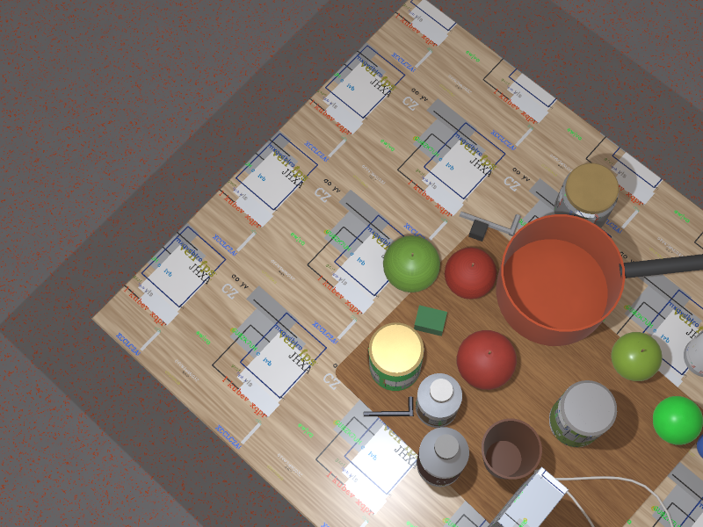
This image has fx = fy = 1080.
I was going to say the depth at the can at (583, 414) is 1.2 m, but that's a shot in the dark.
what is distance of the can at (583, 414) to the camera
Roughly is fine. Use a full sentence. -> The camera depth at the can at (583, 414) is 1.4 m.
